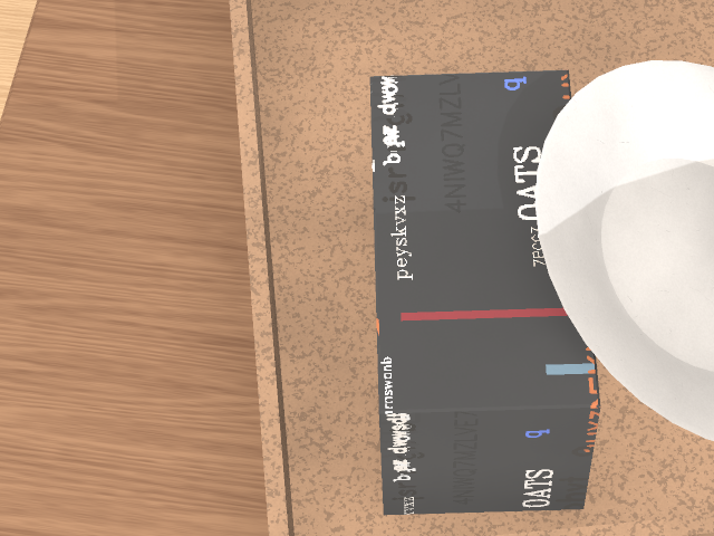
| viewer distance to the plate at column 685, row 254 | 652 mm |
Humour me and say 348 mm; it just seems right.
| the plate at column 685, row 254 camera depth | 652 mm |
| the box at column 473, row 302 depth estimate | 619 mm |
